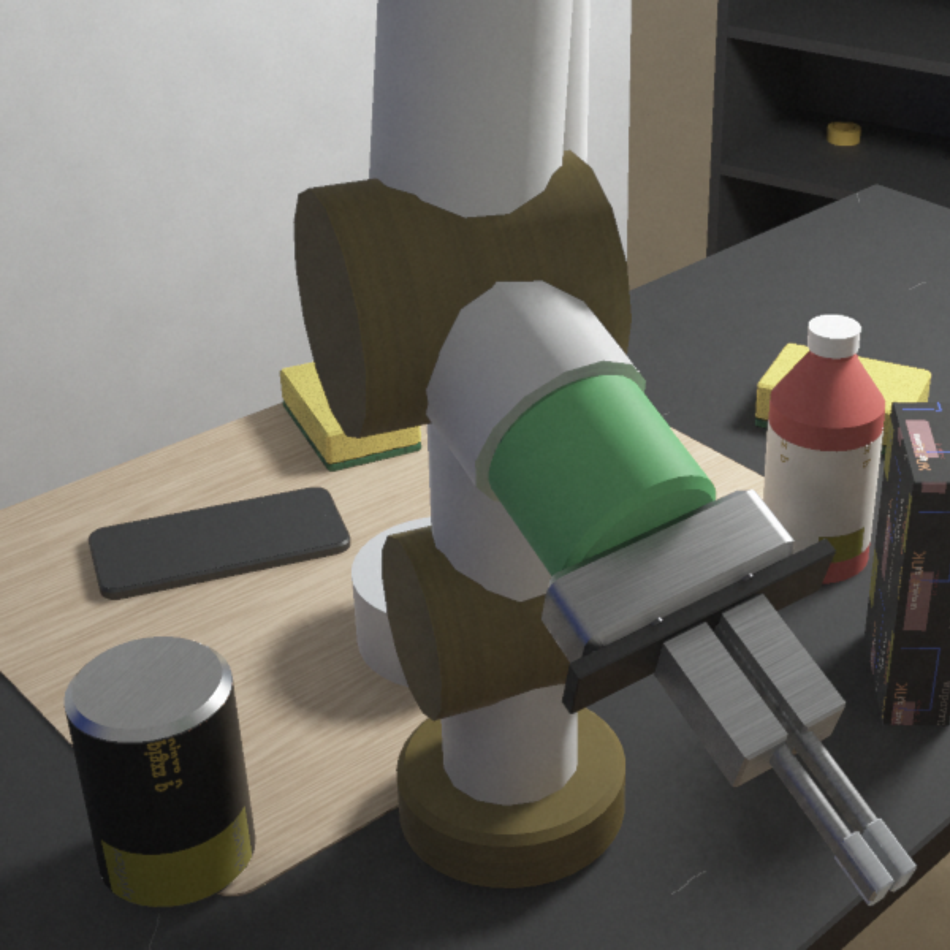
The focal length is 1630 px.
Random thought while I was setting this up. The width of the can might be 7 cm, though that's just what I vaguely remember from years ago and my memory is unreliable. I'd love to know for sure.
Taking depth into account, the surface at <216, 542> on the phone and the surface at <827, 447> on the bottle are 38.2 cm apart.
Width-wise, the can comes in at 7.2 cm.
